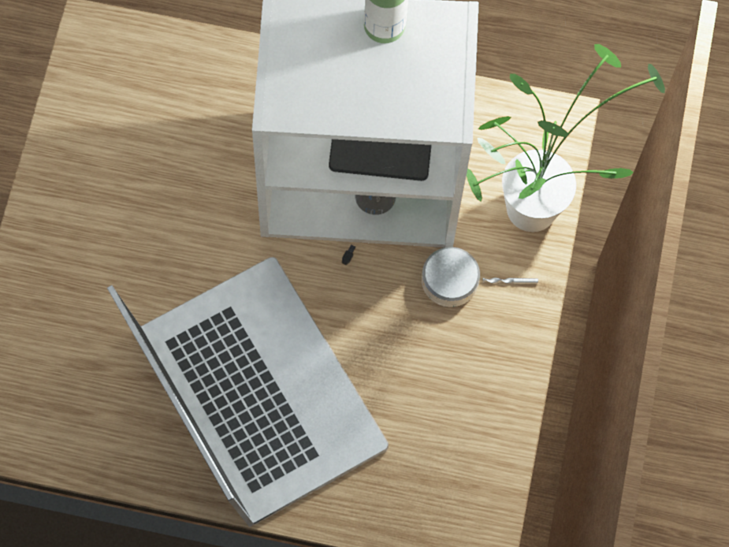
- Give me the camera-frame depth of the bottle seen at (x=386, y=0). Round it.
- 236 cm
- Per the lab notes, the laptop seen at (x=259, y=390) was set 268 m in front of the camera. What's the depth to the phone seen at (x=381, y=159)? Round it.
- 260 cm
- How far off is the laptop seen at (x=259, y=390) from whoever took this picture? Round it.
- Roughly 268 cm. The 268 m figure must have the wrong number or unit.
